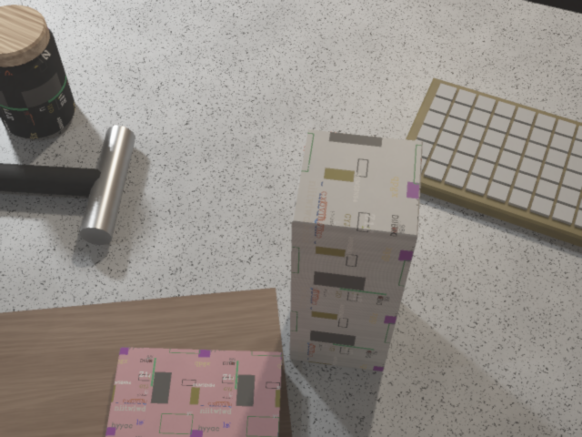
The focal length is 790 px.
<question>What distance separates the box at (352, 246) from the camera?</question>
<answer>464 millimetres</answer>
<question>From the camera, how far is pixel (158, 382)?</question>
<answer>577 millimetres</answer>
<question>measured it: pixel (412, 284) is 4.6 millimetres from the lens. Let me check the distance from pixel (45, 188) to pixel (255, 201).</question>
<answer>182 millimetres</answer>
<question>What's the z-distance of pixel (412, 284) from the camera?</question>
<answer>It looks closer to 647 millimetres, so I'd double-check that 4.6 millimetres.</answer>
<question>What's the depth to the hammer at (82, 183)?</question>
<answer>675 millimetres</answer>
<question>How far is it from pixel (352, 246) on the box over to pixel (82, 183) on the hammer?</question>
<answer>305 millimetres</answer>
